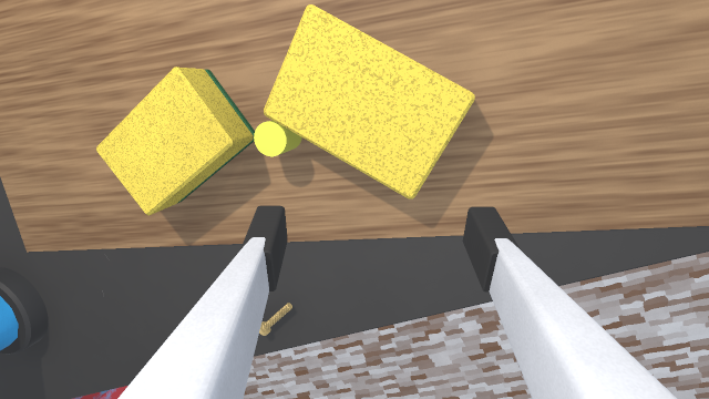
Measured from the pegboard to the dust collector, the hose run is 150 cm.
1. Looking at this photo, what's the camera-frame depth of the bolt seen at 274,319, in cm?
The bolt seen at 274,319 sits about 33.2 centimeters away.
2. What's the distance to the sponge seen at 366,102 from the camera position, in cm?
Its depth is about 24.3 centimeters.
